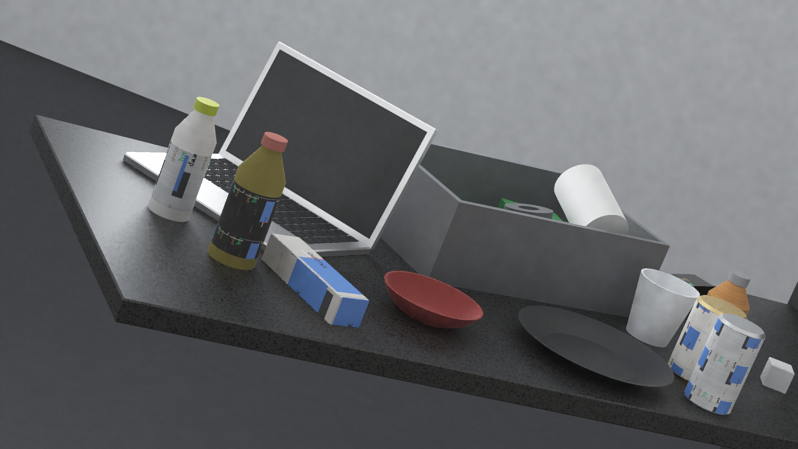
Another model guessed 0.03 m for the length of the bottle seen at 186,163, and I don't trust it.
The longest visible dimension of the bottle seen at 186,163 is 0.16 m.
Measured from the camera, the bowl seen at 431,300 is 2.39 m away.
